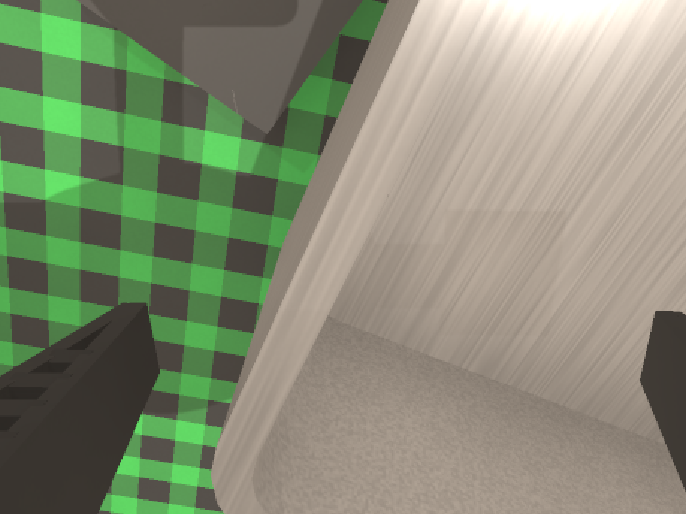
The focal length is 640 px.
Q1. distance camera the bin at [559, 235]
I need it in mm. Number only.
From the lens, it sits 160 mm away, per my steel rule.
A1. 160

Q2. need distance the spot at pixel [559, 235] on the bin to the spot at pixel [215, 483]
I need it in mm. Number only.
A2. 101

